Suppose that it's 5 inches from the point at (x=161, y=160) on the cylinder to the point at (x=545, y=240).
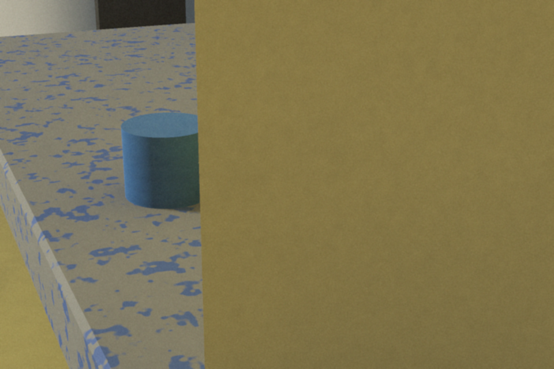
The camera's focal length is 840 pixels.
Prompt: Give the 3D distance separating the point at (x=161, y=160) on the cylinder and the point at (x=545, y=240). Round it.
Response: It comes to 5 inches.

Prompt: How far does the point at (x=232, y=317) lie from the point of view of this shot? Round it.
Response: The camera is 5 inches from the point at (x=232, y=317).

